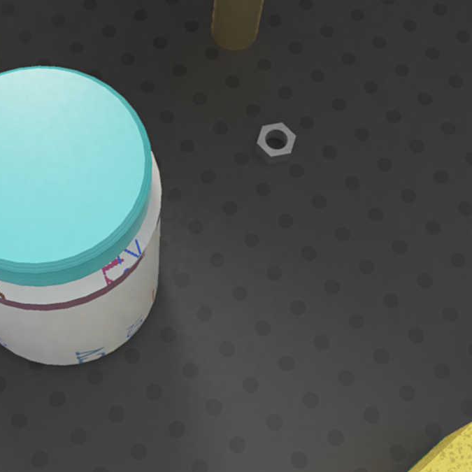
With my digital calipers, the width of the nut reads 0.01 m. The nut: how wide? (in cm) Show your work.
Real span ≈ 1.0 cm (from the question)
Answer: 1.0 cm
